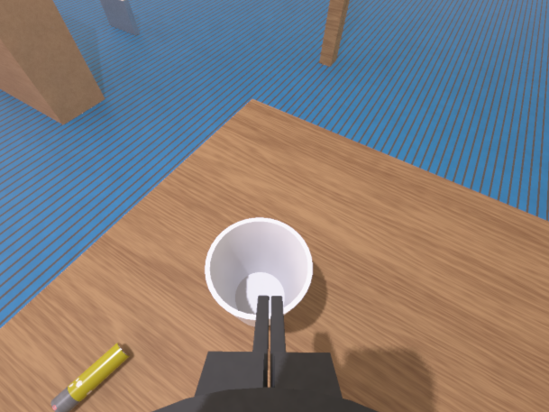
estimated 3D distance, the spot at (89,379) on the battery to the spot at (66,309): 2.7 inches
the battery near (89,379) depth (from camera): 7.9 inches
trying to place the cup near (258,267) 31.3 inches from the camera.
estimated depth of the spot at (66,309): 9.4 inches
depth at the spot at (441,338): 9.3 inches
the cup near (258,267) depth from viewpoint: 9.9 inches
